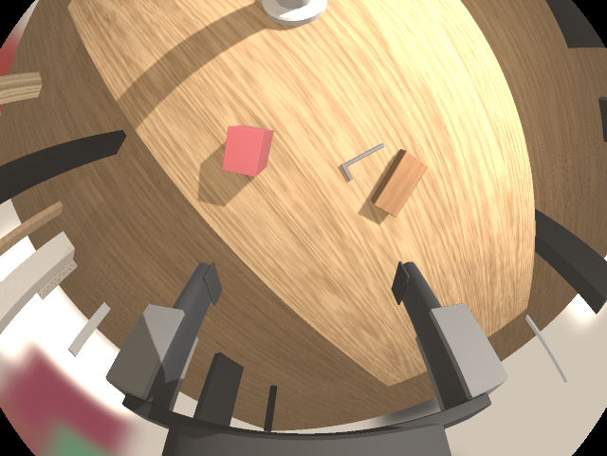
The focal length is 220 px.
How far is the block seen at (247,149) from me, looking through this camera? 23.7cm.
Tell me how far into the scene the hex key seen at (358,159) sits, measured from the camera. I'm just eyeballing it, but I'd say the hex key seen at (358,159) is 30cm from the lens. 29.3cm.
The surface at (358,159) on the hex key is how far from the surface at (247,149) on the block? 15.3cm.
